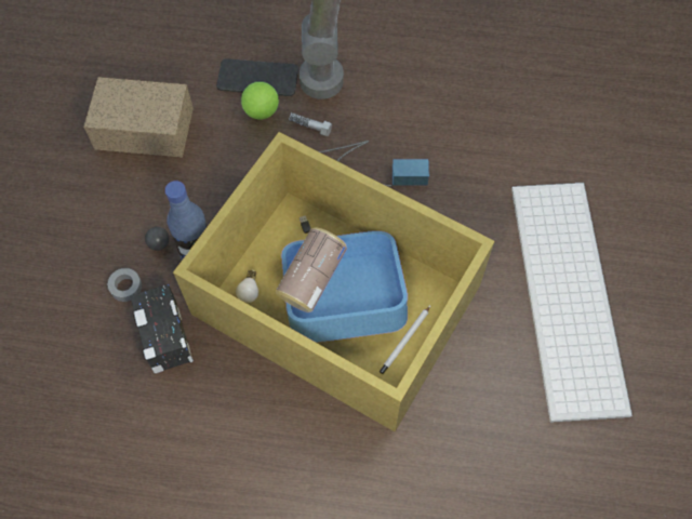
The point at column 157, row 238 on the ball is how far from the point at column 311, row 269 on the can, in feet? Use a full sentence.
The Euclidean distance from the point at column 311, row 269 on the can to the point at column 157, row 238 on the ball measures 1.1 feet.
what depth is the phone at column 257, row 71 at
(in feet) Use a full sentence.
The depth of the phone at column 257, row 71 is 5.6 feet.
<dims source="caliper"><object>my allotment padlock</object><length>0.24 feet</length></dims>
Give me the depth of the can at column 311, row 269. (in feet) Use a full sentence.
The z-distance from the camera to the can at column 311, row 269 is 4.4 feet.
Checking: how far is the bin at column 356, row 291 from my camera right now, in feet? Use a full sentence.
Relative to the camera, the bin at column 356, row 291 sits at a depth of 4.9 feet.
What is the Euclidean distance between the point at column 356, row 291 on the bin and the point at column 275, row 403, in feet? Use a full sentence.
The segment joining the point at column 356, row 291 on the bin and the point at column 275, row 403 has a length of 0.8 feet.
